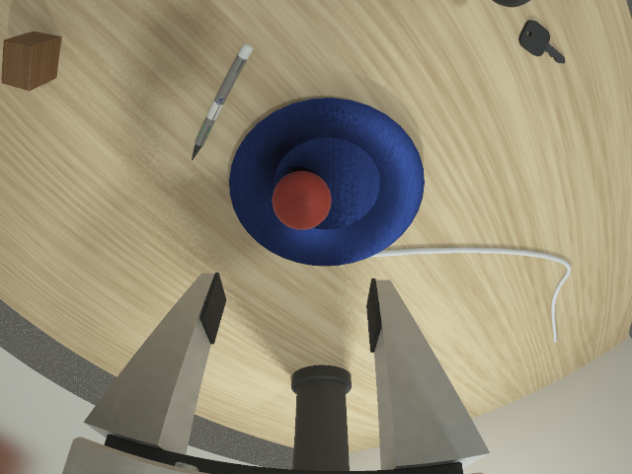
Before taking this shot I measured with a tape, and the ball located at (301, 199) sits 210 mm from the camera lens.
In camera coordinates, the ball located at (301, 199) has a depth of 210 mm.
